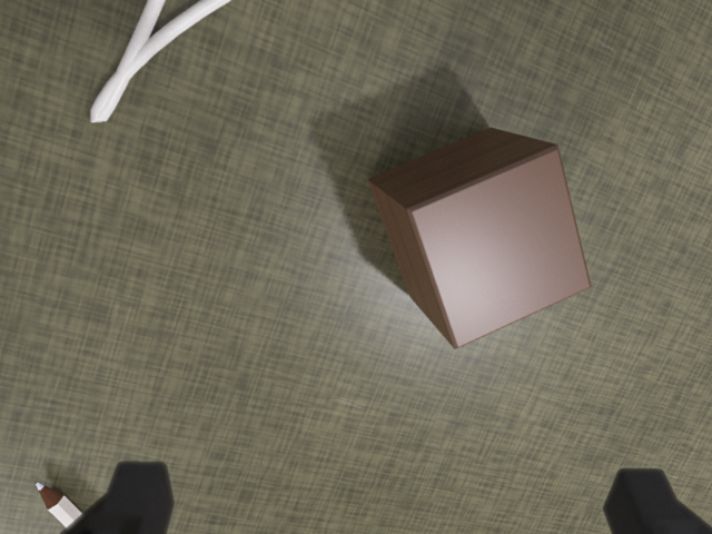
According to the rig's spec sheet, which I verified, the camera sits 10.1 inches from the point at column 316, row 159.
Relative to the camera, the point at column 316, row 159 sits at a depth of 10.1 inches.
